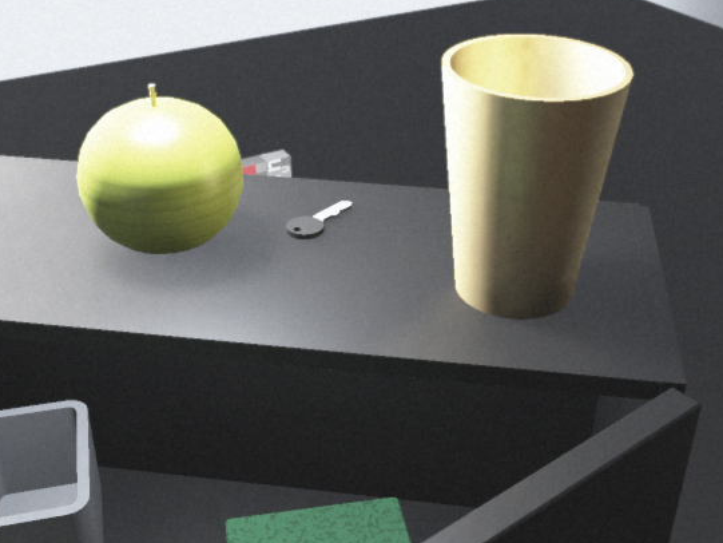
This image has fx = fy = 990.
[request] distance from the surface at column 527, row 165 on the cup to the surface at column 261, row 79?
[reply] 468 centimeters
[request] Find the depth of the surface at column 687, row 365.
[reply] 295.3 centimeters
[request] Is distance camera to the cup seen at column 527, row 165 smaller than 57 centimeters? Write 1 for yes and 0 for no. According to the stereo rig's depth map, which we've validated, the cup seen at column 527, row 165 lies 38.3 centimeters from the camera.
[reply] 1
